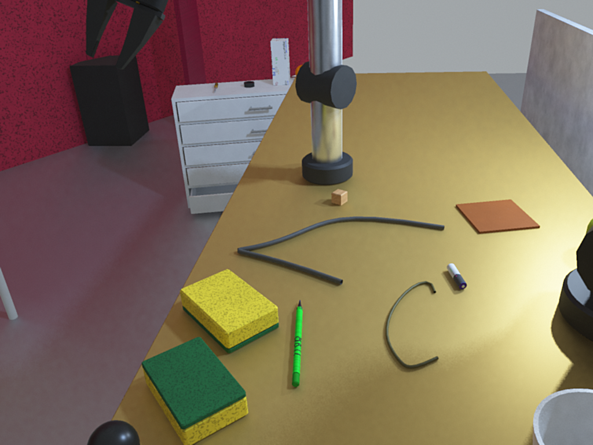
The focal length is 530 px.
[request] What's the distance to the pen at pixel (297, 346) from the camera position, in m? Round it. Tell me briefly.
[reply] Its depth is about 0.57 m.
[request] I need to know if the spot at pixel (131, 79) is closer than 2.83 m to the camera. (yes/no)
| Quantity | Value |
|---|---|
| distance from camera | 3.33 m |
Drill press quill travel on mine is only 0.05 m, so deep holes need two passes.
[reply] No.
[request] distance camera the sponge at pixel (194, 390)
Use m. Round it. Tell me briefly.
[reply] 0.49 m from the camera.
